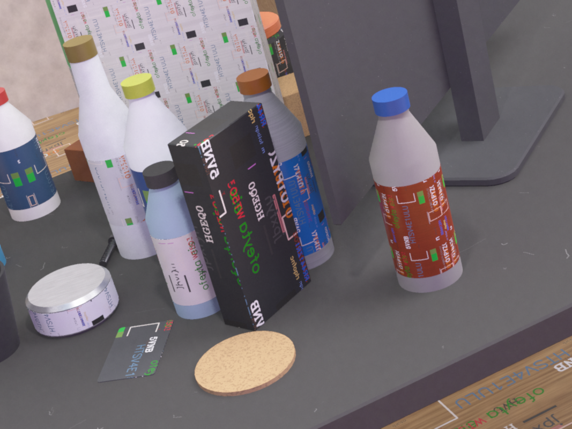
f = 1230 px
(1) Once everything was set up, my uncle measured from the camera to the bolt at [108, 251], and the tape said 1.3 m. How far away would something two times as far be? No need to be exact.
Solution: 2.6 m
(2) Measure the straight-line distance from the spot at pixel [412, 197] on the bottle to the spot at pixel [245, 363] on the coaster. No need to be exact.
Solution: 0.2 m
